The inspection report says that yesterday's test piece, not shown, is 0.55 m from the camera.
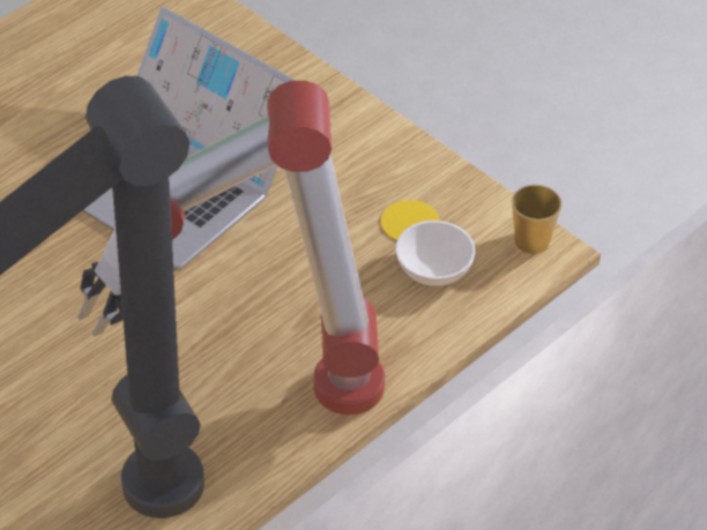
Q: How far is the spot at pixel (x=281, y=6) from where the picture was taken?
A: about 4.83 m
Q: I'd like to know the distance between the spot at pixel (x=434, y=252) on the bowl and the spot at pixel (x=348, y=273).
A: about 0.45 m
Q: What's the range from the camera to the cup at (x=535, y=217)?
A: about 3.21 m
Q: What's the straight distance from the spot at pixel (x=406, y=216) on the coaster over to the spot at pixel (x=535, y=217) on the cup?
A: about 0.22 m
